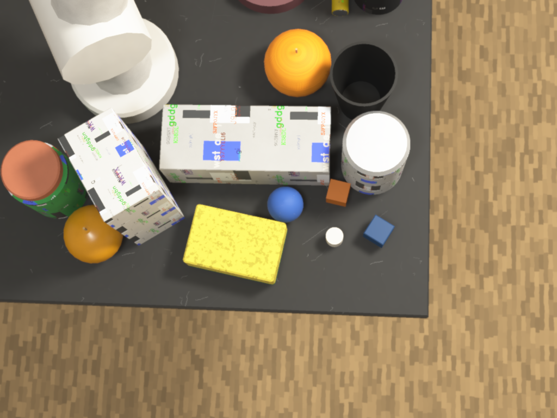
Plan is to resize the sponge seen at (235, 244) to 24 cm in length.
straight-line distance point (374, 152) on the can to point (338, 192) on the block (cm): 9.8
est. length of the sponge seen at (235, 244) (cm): 11
